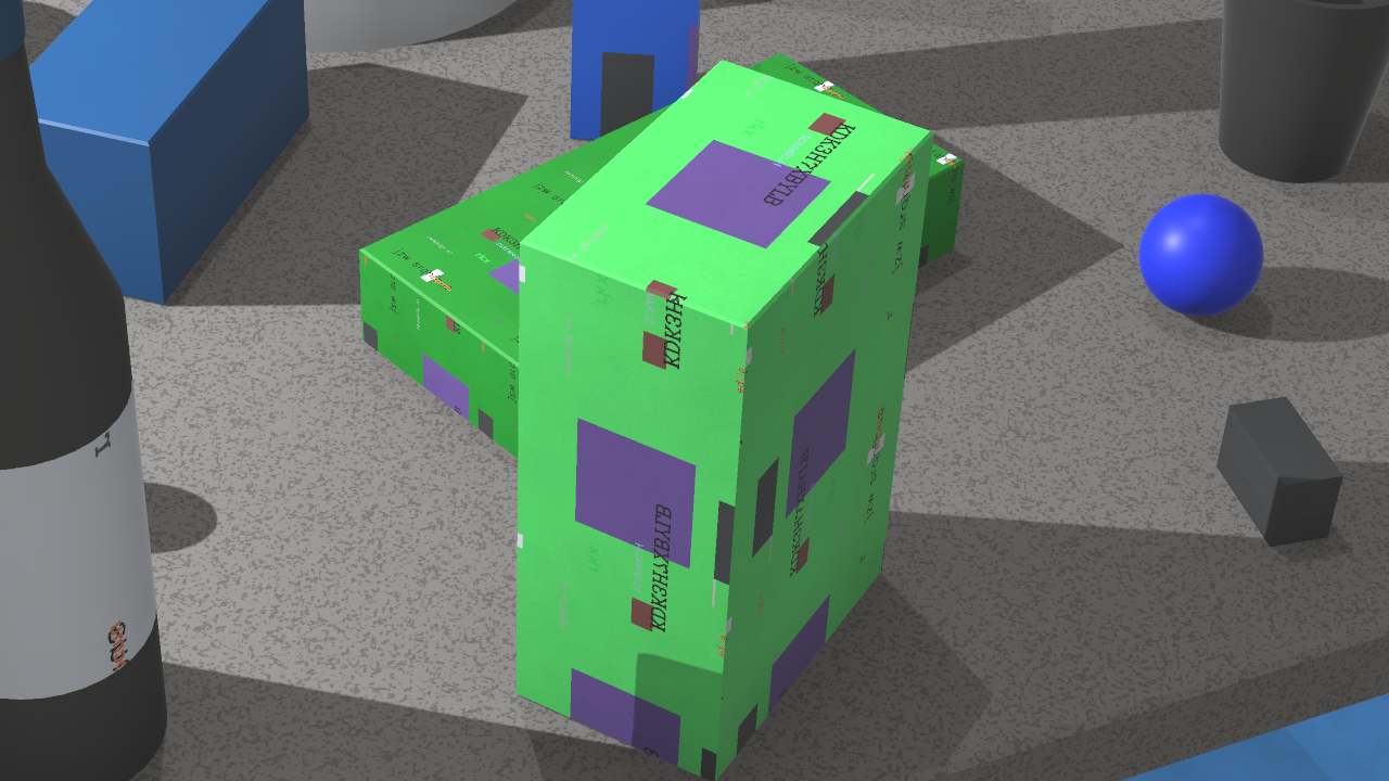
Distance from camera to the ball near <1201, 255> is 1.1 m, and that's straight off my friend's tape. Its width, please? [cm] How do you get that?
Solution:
Distance from the camera: about 110.0 cm (from the question)
Endpoints: (1139, 255), (1262, 255)
Apparent span = 1262 - 1139 = 123 px
Focal length: about 2750 px
Real span = distance from the camera * apparent span / focal length = 110.0 * 123 / 2750 = 4.9 cm
